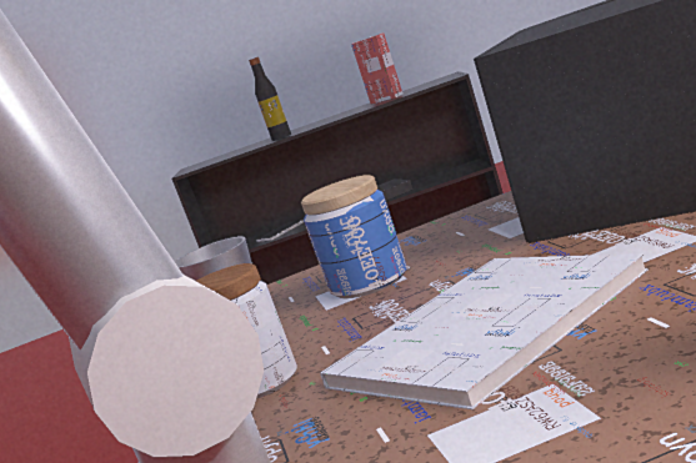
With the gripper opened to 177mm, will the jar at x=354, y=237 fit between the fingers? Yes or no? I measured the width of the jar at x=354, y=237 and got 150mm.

yes

